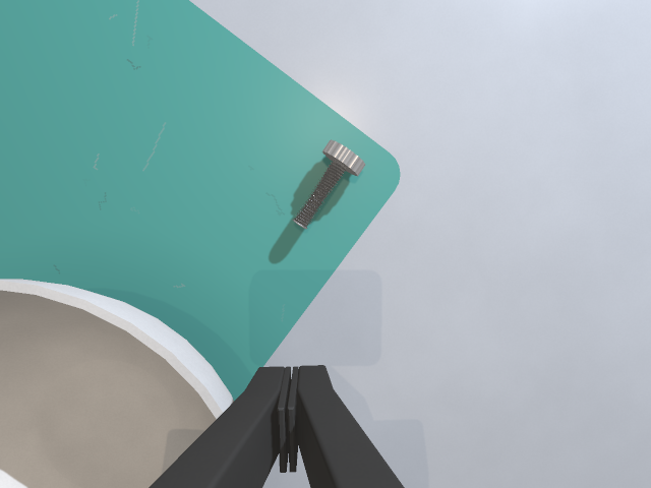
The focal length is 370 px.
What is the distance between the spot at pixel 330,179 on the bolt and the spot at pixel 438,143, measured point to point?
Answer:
About 56 millimetres
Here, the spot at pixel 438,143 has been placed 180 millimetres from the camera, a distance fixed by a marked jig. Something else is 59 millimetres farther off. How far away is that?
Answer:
239 millimetres
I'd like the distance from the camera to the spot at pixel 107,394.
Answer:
About 186 millimetres
